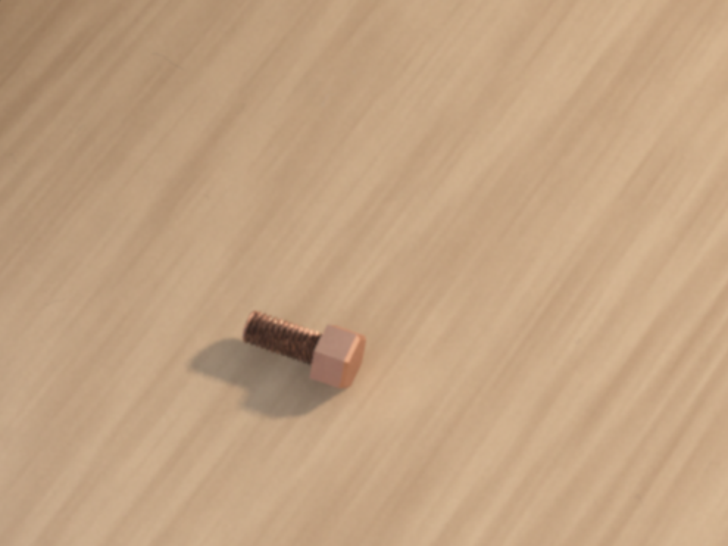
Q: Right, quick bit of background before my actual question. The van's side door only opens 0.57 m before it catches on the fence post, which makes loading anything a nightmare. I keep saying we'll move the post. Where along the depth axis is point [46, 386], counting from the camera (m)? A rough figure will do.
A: around 0.67 m
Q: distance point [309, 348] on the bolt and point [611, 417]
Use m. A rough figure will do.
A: around 0.09 m
